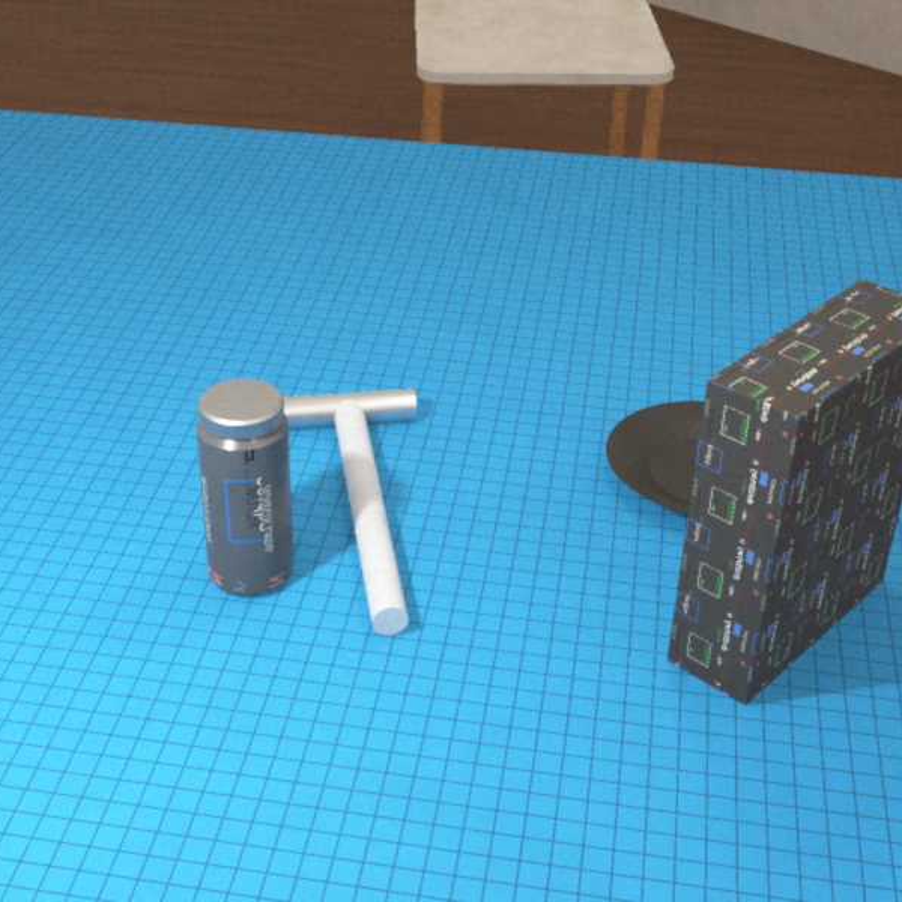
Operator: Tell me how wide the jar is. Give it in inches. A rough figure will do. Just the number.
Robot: 2
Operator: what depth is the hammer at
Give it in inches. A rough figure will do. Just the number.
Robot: 44
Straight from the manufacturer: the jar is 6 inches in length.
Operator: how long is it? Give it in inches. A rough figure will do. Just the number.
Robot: 6
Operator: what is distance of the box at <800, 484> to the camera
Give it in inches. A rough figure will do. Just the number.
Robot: 34
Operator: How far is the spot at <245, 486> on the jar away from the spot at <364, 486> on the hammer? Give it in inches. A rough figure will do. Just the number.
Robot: 6
